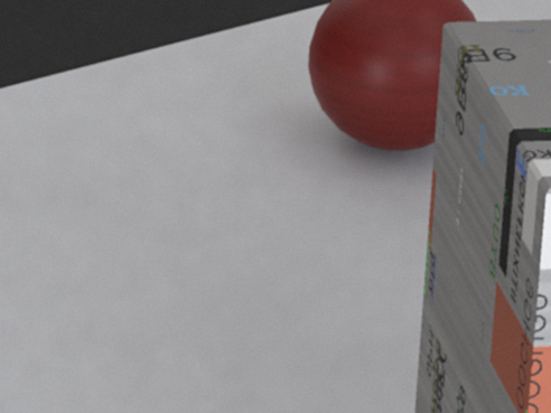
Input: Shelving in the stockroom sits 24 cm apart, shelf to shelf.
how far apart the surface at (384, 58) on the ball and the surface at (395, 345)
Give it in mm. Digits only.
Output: 96
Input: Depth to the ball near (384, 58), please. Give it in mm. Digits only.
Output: 1077
